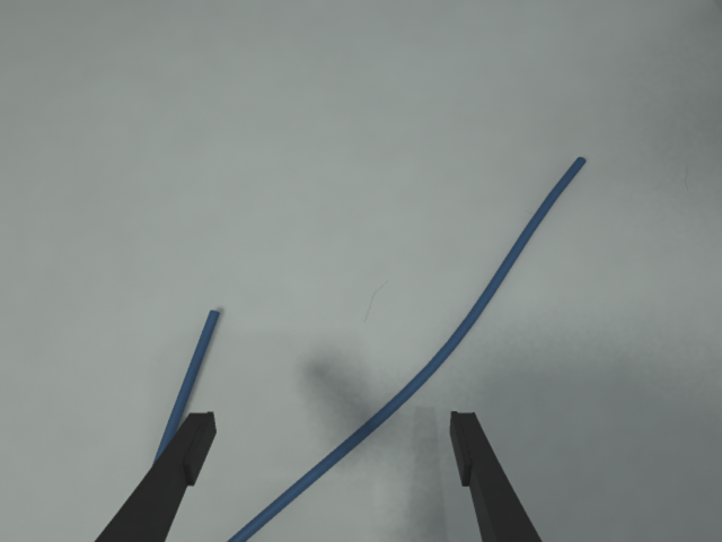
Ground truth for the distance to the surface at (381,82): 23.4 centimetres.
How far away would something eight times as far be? Going by the figure you gave, it's 187.2 centimetres.
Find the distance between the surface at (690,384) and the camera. It's 16.6 centimetres away.
